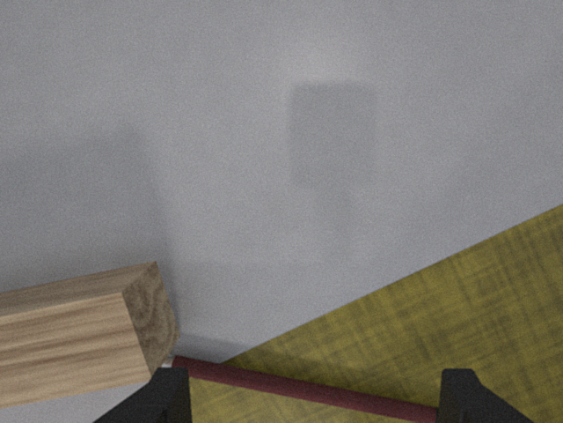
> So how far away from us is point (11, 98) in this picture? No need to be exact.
The depth is 7 inches.
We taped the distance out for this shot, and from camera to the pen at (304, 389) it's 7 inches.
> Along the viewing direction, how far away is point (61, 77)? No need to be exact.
The camera is 6 inches from point (61, 77).
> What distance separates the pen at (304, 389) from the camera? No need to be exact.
That's given as 7 inches.
